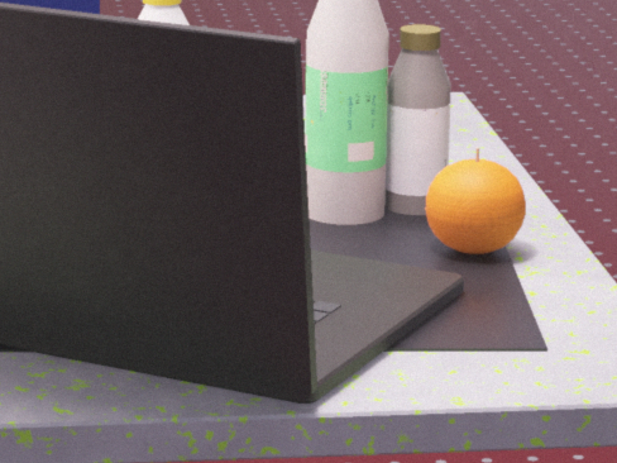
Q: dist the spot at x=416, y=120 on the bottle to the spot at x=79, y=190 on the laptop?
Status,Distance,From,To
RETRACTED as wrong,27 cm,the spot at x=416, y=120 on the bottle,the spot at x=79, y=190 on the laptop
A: 41 cm
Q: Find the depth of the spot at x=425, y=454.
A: 307 cm
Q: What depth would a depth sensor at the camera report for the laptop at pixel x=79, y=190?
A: 147 cm
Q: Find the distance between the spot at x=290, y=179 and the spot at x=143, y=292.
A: 14 cm
